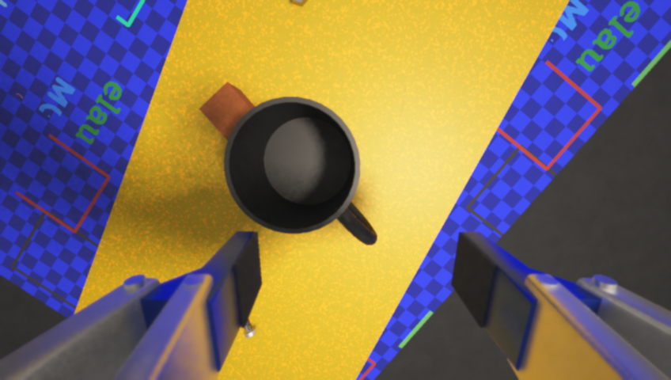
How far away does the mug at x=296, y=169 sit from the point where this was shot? Estimated at 225 mm.
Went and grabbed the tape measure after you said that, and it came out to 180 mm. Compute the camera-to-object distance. The stated value is 180 mm.
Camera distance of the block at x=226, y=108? It's 158 mm away.
